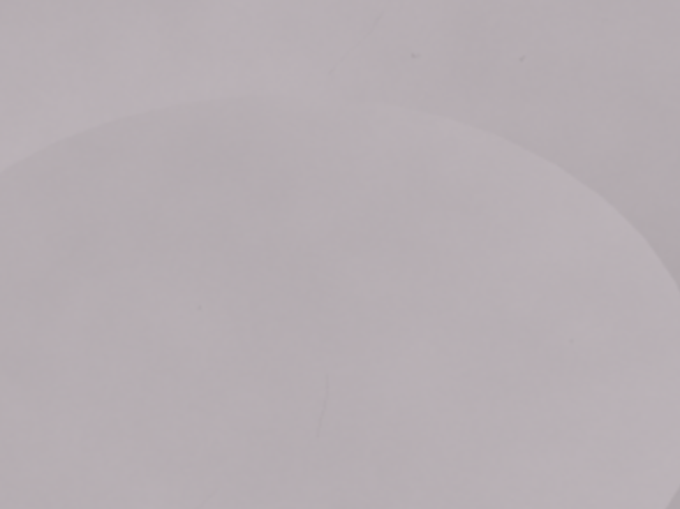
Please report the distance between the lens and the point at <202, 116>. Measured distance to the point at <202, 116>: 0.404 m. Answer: 0.404 m
